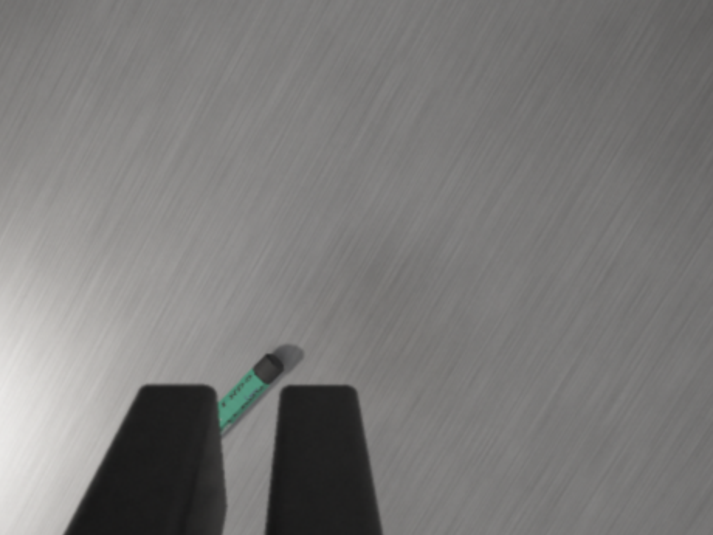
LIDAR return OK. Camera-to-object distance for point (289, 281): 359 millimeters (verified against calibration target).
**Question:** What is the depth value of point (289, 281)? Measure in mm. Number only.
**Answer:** 359

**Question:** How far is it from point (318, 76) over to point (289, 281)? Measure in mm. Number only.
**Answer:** 105

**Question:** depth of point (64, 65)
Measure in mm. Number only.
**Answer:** 355

